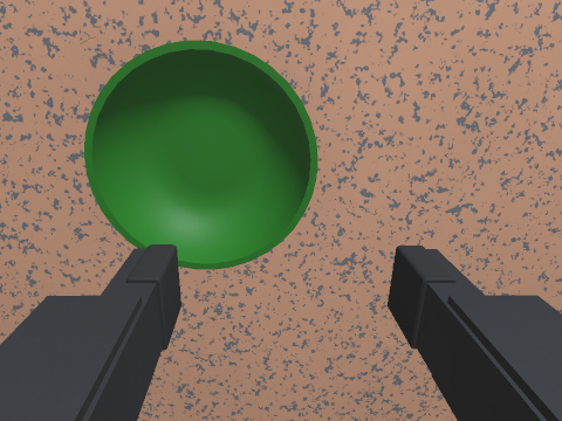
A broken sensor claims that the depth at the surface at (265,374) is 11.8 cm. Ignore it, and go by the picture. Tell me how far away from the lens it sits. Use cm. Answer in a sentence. That's 21.6 cm.
